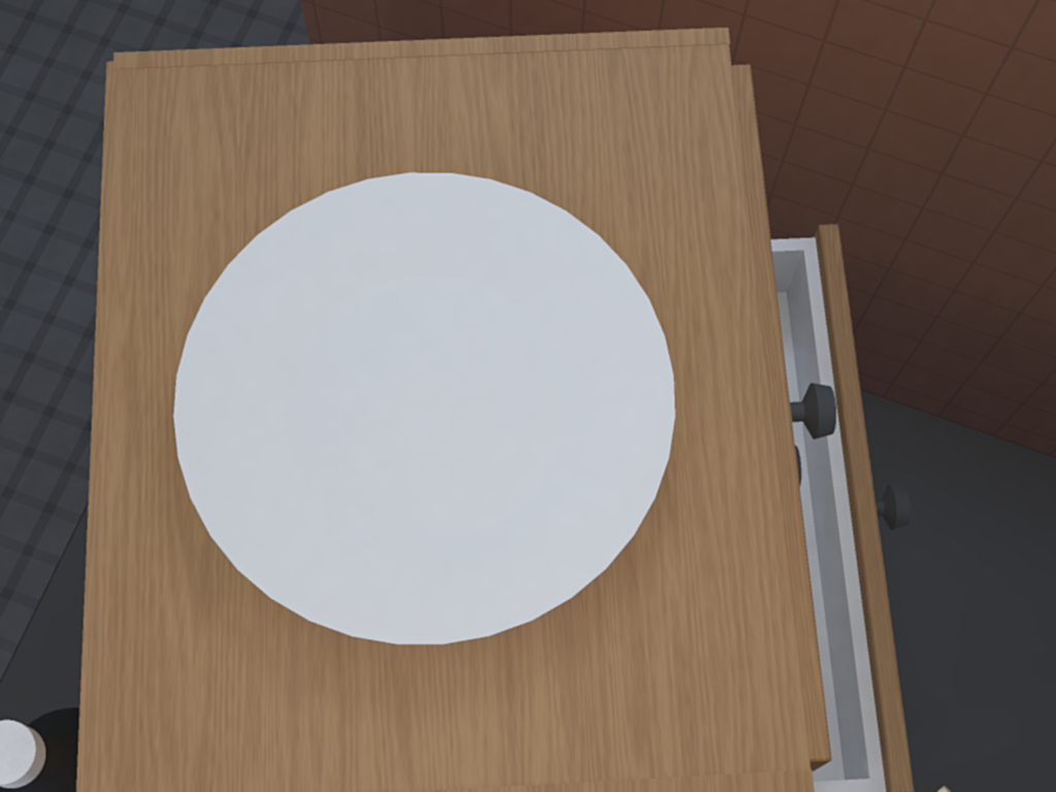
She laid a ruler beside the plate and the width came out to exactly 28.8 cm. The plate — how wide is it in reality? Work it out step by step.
Actual size = 28.8 cm (given)
There's nothing to calculate: the width is 28.8 cm.
